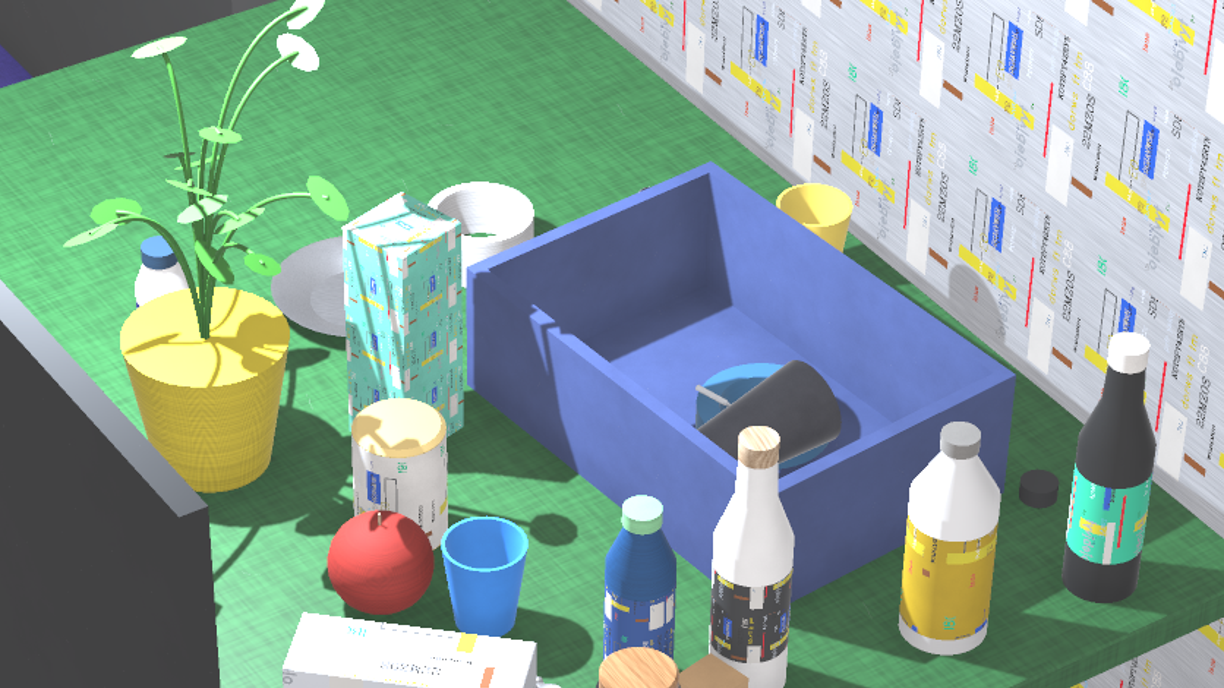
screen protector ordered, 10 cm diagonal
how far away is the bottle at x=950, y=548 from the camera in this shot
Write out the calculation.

Real span ≈ 6.6 cm
Edge pixels: (907, 534), (994, 542)
Apparent span = √((994 − 907)² + (542 − 534)²) = 87 px
Focal length ≈ 3780 px
Distance from the camera = focal length × real span / apparent span = 3780 × 6.6 / 87 = 286.8 cm
